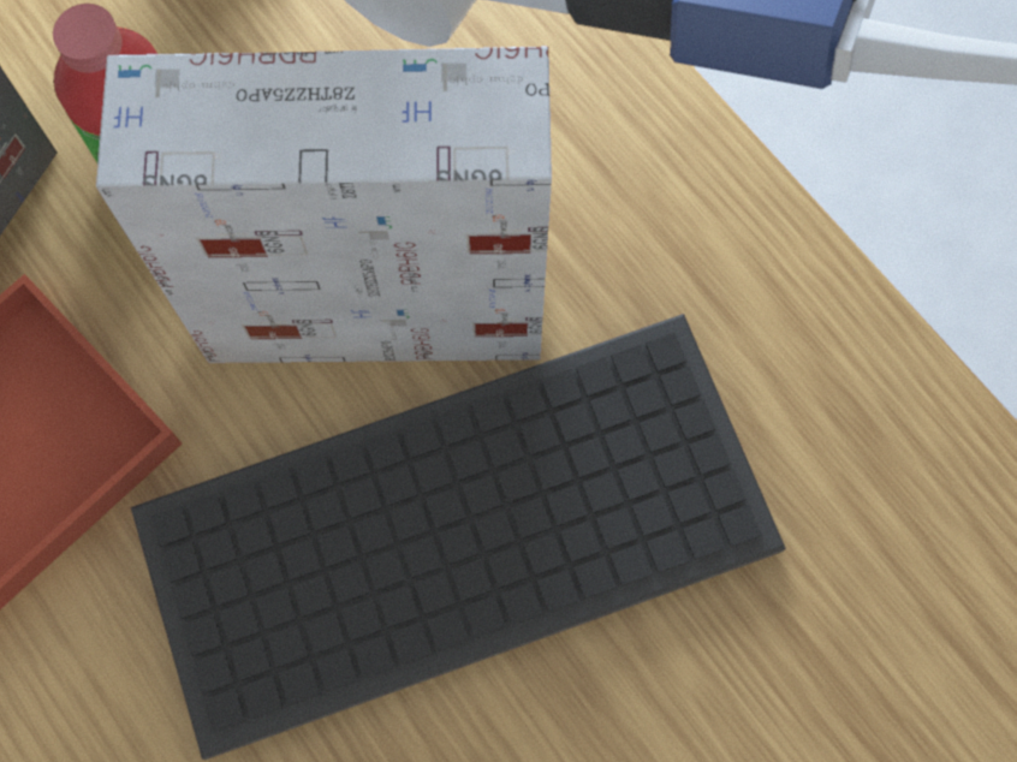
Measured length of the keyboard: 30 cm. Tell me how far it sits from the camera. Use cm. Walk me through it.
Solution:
True size ≈ 30.0 cm (from the question)
Endpoints: (166, 634), (733, 429)
Size in pixels = √((733 - 166)² + (634 - 429)²) = 603 px
Focal length ≈ 1500 px
Distance from the camera = focal length · true size / size in pixels = 1500 · 30.0 / 603 = 74.6 cm
